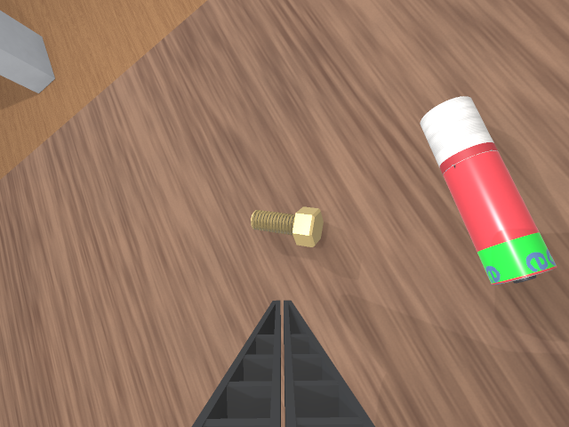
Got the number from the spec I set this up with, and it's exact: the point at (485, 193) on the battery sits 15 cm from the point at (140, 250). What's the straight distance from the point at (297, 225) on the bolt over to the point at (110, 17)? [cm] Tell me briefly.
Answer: Straight line: 138.8 cm.
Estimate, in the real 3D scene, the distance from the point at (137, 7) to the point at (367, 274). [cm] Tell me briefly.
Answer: Straight line: 133.7 cm.
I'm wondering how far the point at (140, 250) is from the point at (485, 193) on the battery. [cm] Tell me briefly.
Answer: According to the information above, 15 cm.
